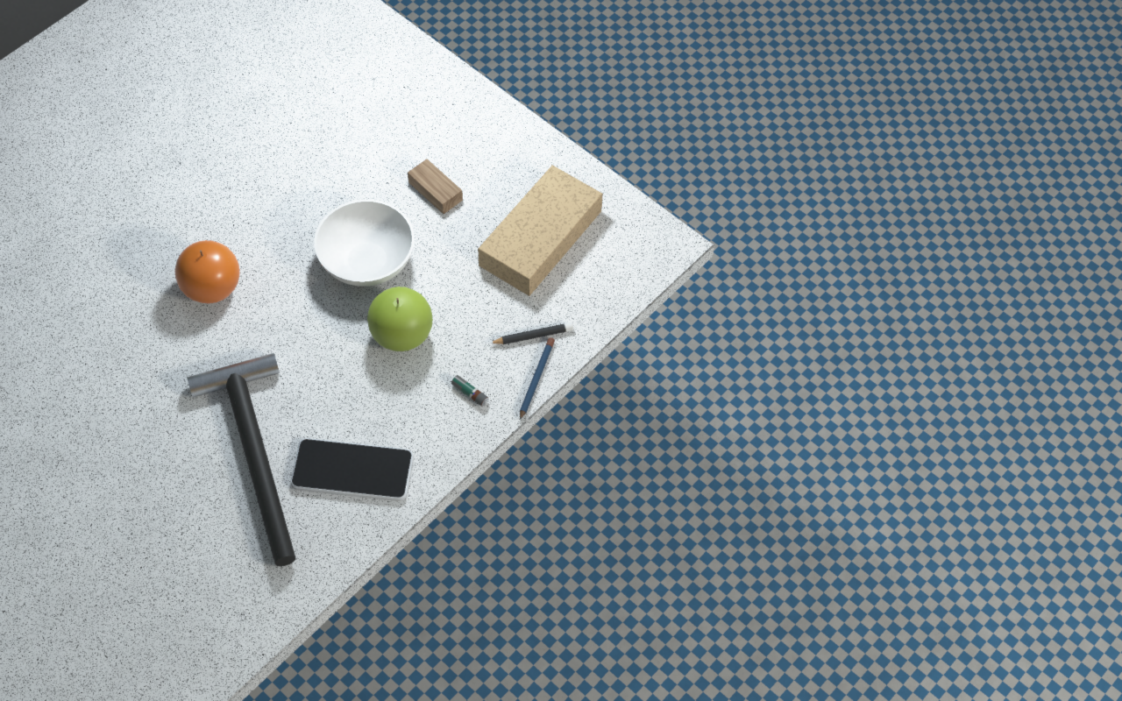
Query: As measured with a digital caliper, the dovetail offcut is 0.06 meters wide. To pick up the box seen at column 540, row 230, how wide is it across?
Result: around 0.09 meters
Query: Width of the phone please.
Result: around 0.07 meters
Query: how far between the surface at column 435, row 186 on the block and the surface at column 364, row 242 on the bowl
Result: around 0.12 meters
